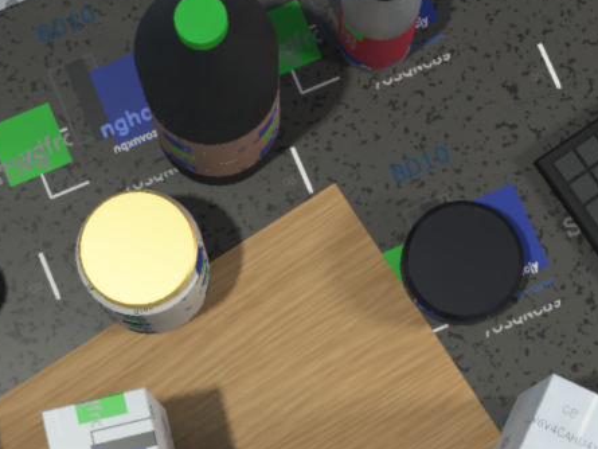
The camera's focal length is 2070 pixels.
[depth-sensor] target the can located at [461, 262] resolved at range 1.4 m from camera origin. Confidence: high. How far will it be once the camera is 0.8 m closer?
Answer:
0.6 m.
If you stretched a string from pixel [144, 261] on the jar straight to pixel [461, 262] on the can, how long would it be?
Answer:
0.234 m.
